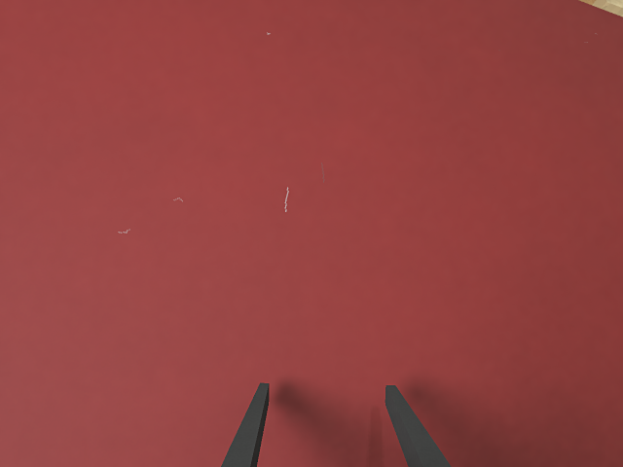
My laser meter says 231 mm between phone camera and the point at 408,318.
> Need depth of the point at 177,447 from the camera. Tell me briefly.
It's 173 mm away.
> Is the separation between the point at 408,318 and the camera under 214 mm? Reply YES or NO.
NO
